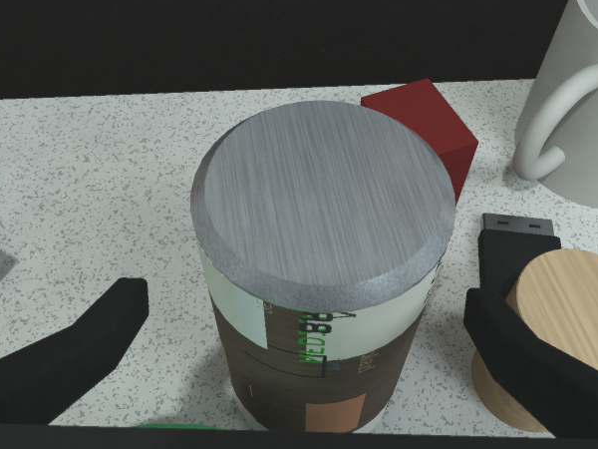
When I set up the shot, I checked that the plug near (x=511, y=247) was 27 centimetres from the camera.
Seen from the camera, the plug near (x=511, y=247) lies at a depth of 27 centimetres.
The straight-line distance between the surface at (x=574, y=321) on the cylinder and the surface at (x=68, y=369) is 15.1 centimetres.
